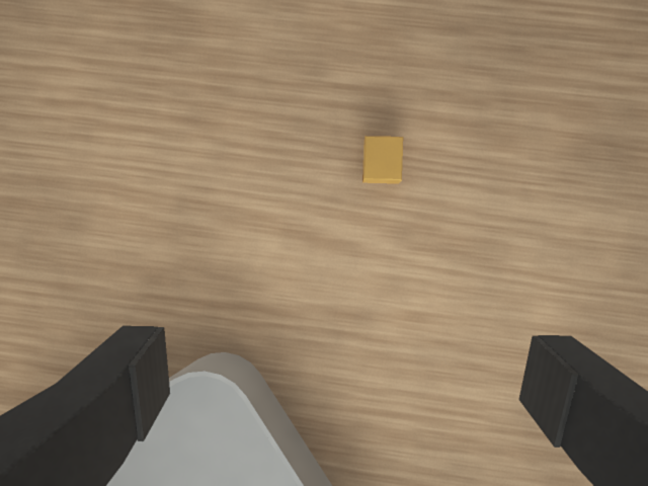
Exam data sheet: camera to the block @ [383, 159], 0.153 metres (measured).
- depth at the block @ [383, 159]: 0.153 metres
